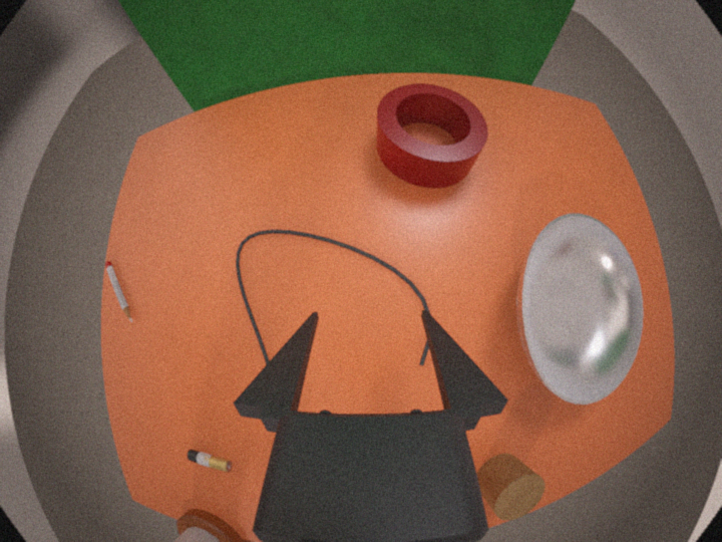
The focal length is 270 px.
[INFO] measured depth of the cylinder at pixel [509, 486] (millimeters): 142
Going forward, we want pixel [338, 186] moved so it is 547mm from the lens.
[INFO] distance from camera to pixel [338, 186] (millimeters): 262
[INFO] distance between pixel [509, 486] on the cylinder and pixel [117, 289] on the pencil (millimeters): 462
